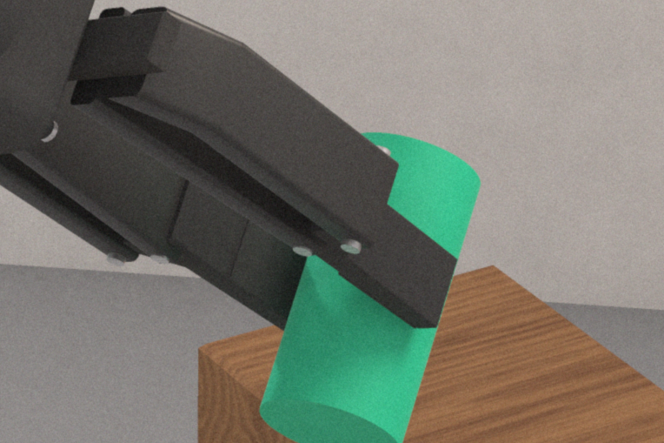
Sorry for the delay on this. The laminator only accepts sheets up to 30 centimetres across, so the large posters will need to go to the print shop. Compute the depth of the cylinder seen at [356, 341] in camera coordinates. 107.5 centimetres
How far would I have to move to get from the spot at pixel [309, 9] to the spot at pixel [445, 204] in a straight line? 217.1 centimetres
